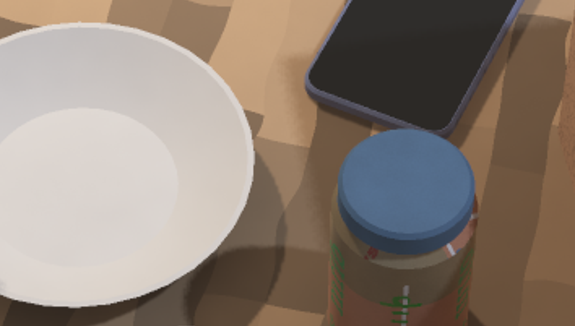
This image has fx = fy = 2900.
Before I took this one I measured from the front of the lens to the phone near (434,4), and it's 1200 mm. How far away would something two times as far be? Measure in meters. 2.4
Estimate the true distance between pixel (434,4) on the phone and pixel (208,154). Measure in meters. 0.12
